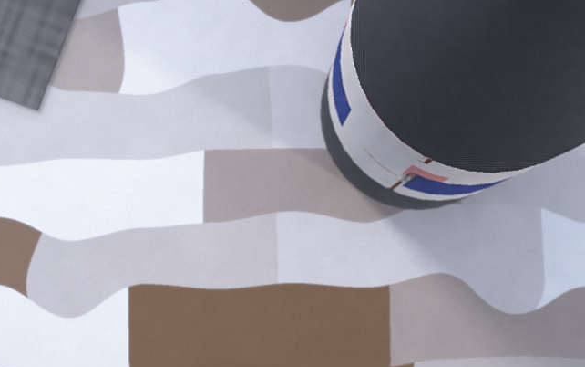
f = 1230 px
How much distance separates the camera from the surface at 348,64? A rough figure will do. In camera coordinates, the surface at 348,64 has a depth of 28 cm.
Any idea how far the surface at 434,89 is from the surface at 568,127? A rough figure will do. The distance from the surface at 434,89 to the surface at 568,127 is 3 cm.
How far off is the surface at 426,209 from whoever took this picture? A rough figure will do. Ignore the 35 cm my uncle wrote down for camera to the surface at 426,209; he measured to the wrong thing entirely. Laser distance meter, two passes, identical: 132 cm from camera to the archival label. The range from the camera to the surface at 426,209 is 38 cm.
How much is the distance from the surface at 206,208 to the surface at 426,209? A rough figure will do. From the surface at 206,208 to the surface at 426,209 it is 7 cm.
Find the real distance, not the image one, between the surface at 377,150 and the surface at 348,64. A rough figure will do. The distance from the surface at 377,150 to the surface at 348,64 is 3 cm.
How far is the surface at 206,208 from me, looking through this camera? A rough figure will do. Measured from the camera, the surface at 206,208 is 38 cm away.
